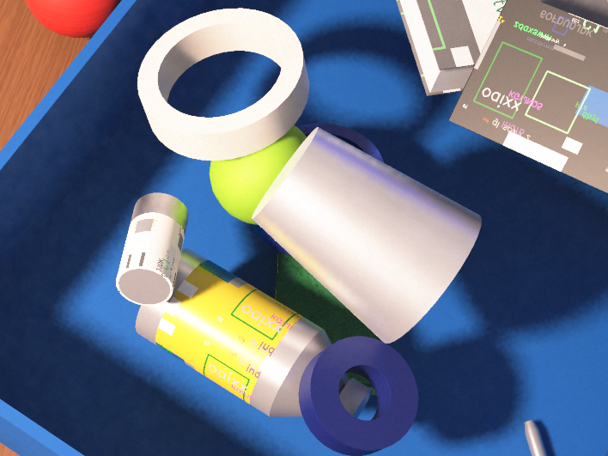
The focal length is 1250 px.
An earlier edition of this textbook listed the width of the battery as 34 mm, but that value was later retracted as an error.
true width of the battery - 32 mm
